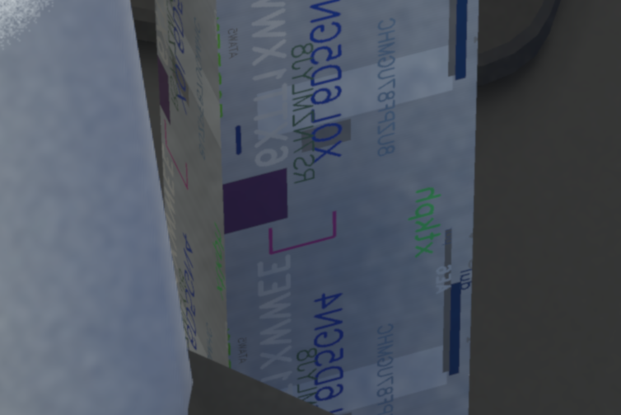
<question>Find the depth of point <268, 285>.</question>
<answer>75.3 centimetres</answer>
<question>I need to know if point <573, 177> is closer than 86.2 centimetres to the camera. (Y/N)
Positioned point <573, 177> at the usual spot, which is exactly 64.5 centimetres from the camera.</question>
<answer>Y</answer>
